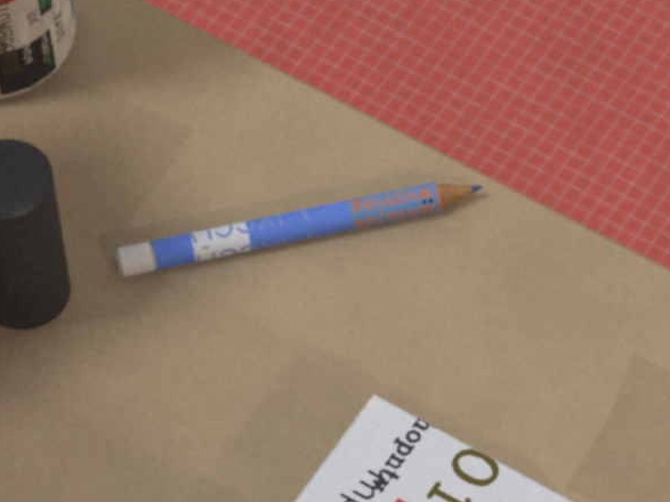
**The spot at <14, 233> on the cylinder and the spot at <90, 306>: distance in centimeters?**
5.6

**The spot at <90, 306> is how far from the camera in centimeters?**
101.9

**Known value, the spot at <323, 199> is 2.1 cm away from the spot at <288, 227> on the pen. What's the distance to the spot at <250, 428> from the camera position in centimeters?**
102.1

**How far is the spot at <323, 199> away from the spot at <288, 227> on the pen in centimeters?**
2.1

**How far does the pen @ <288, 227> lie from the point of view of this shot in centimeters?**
105

